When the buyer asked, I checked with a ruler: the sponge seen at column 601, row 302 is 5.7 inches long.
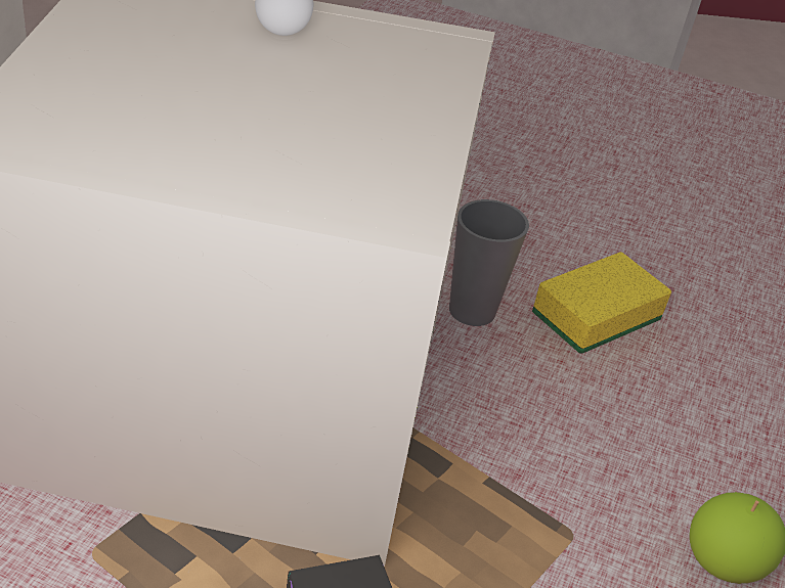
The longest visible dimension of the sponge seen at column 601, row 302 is 5.7 inches.
